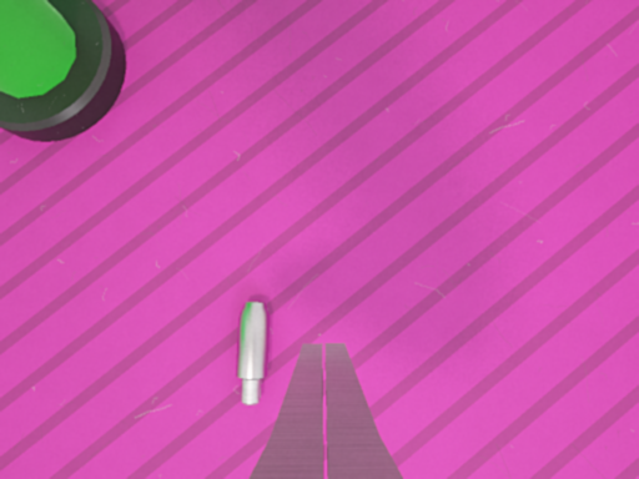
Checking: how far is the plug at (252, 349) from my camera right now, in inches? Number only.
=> 8.1
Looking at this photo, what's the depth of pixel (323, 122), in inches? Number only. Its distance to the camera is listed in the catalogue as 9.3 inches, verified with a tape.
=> 9.3
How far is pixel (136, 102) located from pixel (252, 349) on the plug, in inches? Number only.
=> 6.2
